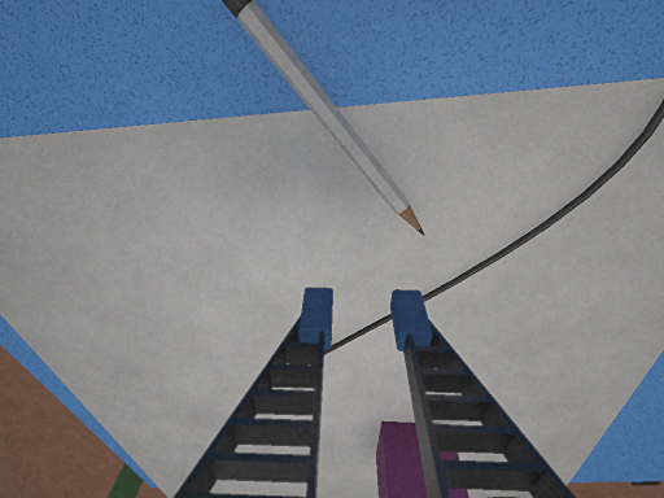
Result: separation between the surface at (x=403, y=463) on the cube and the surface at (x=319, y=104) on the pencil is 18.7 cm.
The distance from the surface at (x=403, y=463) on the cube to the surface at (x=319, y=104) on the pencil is 18.7 cm.
